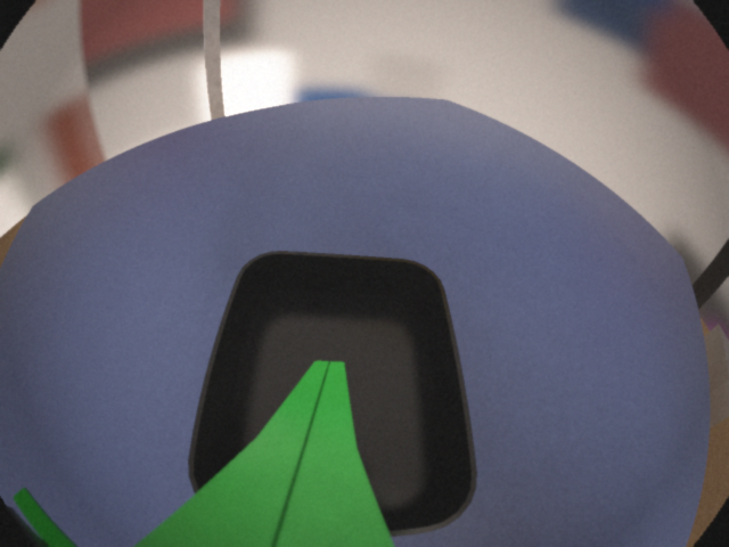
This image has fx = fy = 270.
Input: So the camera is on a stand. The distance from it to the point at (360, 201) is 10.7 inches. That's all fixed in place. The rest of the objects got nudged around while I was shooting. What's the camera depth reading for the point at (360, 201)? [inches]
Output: No need to estimate: it's 10.7 inches.
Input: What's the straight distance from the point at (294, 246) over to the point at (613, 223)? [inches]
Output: It comes to 23.3 inches.
